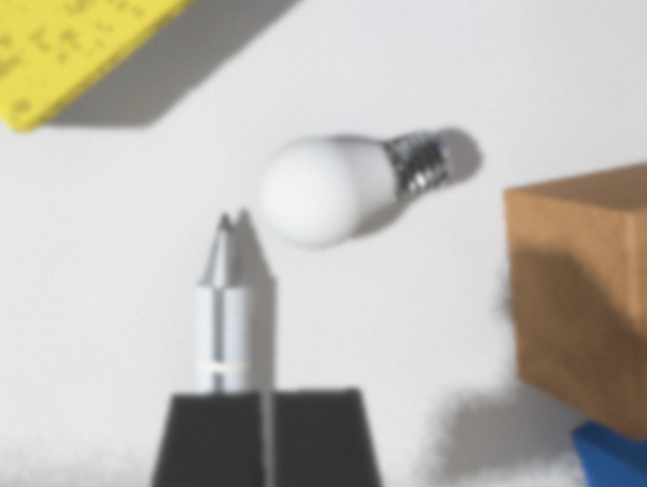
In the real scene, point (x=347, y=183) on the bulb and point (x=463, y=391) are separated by 74 mm, point to point.
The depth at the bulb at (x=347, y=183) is 194 mm.
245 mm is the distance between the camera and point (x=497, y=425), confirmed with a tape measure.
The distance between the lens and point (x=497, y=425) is 245 mm.
